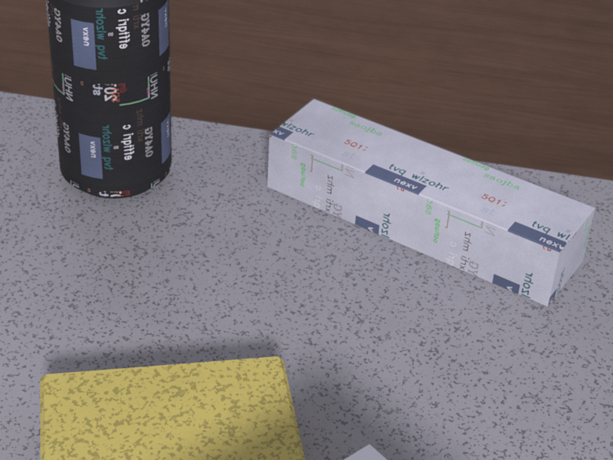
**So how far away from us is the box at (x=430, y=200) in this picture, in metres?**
0.701

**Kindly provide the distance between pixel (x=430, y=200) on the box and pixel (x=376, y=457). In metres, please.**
0.277

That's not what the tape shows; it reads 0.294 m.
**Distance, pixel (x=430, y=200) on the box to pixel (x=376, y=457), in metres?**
0.294

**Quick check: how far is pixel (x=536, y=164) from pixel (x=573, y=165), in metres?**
0.063

